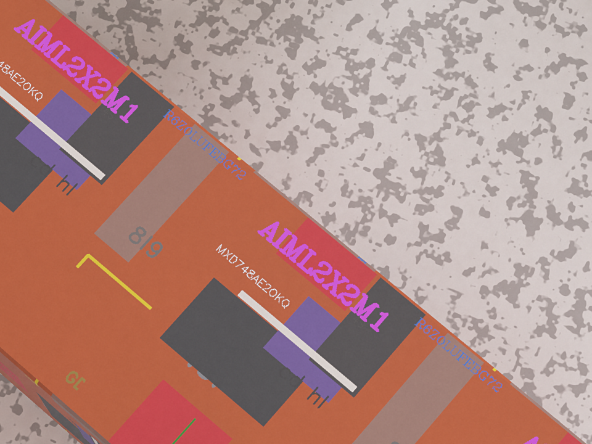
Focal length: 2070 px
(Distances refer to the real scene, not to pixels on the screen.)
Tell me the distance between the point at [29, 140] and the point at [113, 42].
8.3 cm.
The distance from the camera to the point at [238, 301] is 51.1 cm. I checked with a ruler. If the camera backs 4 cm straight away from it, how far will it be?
55.1 cm.
